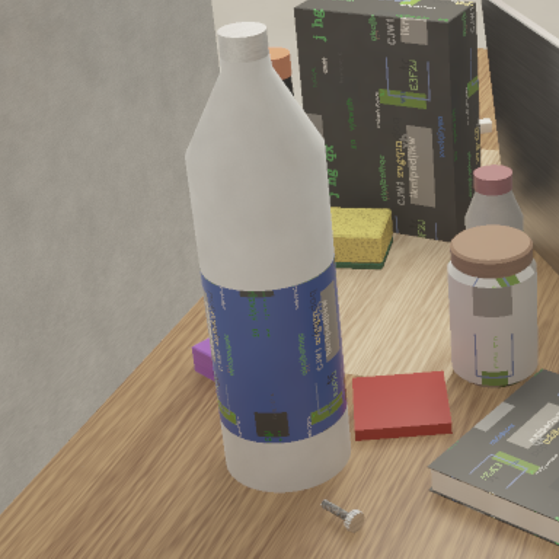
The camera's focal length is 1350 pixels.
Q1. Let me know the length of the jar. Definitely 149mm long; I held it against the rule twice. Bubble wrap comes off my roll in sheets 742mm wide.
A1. 149mm

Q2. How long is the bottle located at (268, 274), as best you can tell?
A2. 398mm

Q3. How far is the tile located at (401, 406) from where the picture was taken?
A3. 1233mm

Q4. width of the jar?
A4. 79mm

